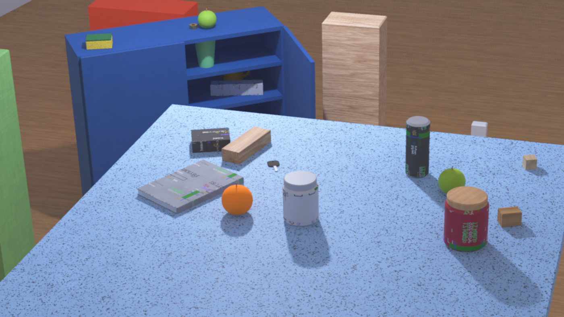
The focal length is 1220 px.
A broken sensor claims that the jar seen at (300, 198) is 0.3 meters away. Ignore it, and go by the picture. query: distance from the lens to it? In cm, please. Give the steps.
Physical size ≈ 7.4 cm
Edge pixels: (283, 199), (318, 198)
Size in pixels = √((318 − 283)² + (199 − 198)²) = 35 px
Depth = focal length × physical size / size in pixels = 1220 × 7.4 / 35 = 257.9 cm
